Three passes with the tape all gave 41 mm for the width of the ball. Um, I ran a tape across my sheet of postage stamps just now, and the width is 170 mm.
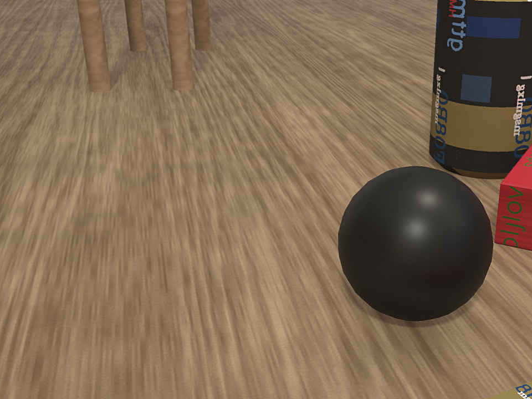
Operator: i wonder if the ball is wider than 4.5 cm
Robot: No
